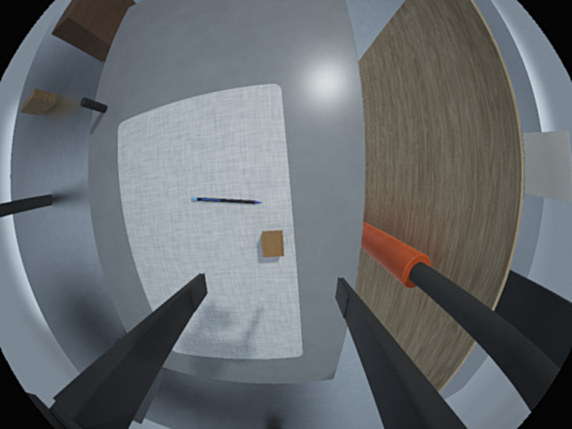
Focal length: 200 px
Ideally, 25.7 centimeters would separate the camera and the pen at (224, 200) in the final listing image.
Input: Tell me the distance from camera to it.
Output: 34.4 centimeters
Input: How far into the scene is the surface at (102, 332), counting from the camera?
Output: 115.1 centimeters
